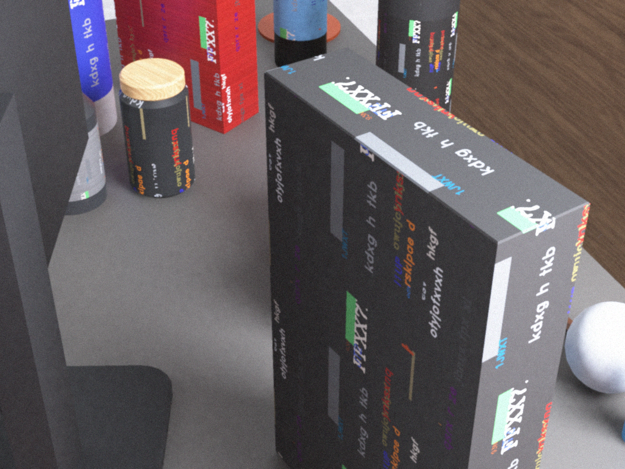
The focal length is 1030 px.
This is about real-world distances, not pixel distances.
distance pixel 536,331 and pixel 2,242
It's about 27.1 centimeters.
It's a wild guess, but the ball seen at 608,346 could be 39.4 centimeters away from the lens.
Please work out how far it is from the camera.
Approximately 71.4 centimeters.
